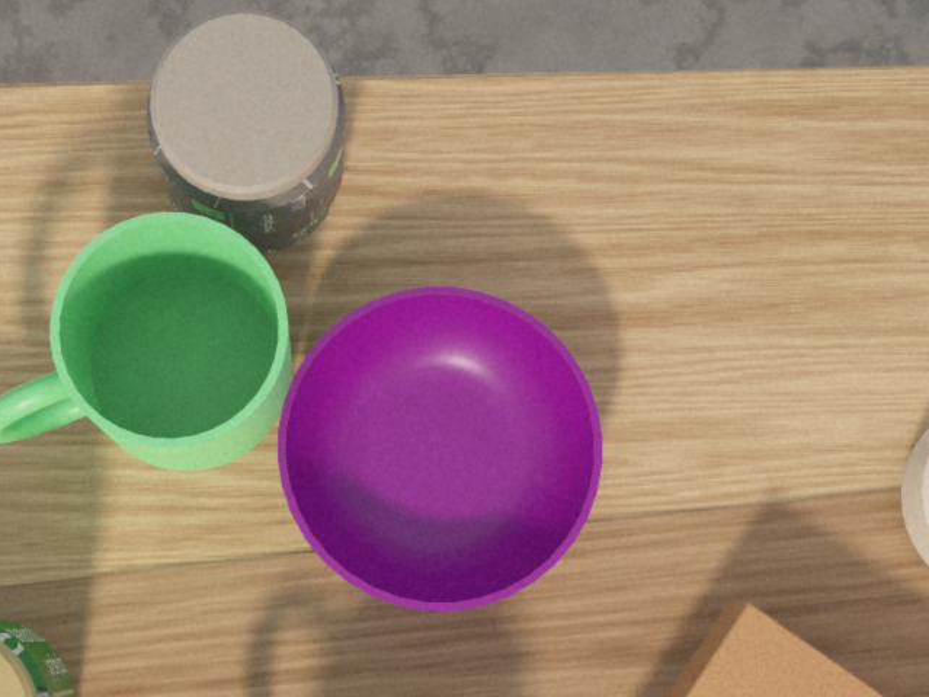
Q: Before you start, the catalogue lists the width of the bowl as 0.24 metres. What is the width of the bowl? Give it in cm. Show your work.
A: True size = 24.0 cm (as stated)
There's nothing to calculate: the width is 24.0 cm.
